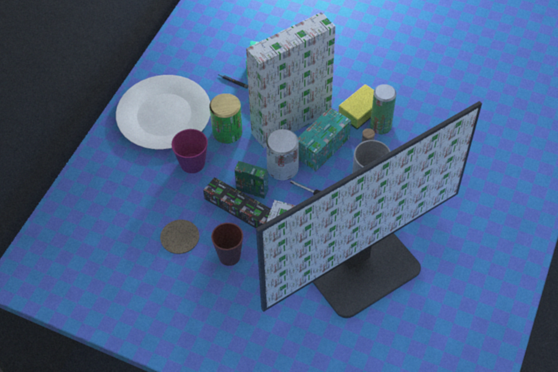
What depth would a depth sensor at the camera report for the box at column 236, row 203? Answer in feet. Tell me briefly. Along the camera's viewing axis, the box at column 236, row 203 is 6.6 ft out.
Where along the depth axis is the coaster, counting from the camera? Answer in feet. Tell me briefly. The camera is separated from the coaster by 6.5 ft.
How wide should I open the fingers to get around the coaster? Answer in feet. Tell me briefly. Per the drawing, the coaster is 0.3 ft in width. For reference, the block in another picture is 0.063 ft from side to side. The coaster has a width of 0.3 ft.
